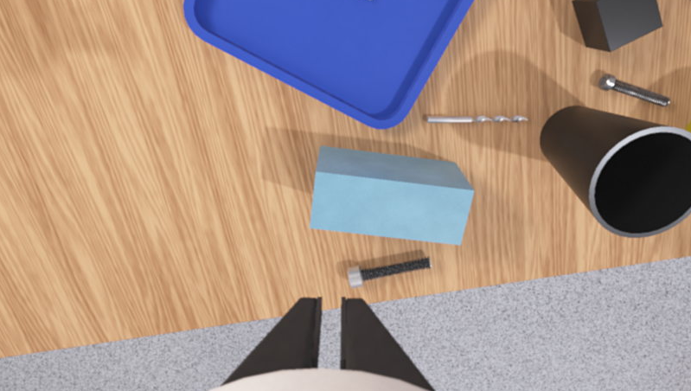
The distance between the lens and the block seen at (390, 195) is 0.32 m.
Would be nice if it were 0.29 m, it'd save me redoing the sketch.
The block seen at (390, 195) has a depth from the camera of 0.32 m.
